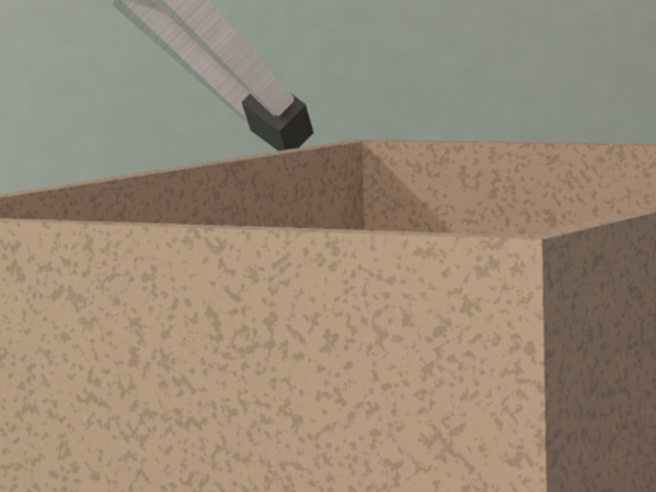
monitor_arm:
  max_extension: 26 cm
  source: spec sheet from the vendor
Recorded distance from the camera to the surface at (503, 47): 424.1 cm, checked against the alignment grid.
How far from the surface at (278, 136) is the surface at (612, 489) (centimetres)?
65.2 cm

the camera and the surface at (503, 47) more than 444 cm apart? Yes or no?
no

